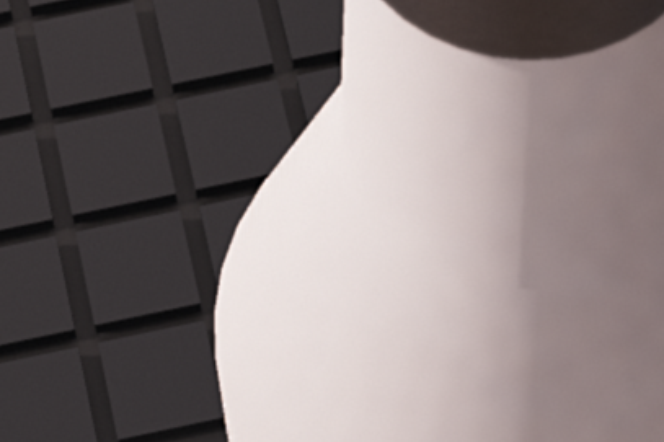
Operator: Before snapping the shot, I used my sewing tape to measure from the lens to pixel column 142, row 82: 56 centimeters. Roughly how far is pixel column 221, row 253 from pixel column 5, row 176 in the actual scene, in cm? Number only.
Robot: 4.4
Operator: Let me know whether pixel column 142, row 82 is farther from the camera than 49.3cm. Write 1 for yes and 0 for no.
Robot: 1
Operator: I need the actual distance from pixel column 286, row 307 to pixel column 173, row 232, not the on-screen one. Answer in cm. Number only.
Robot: 20.1
